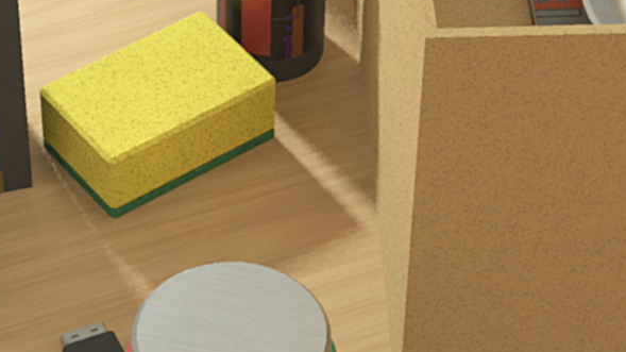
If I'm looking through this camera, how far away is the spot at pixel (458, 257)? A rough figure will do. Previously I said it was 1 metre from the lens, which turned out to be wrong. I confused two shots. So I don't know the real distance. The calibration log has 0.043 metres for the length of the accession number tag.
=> about 1.1 metres
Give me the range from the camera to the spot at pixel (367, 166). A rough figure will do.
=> about 1.27 metres
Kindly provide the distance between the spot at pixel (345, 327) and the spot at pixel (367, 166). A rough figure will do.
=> about 0.1 metres
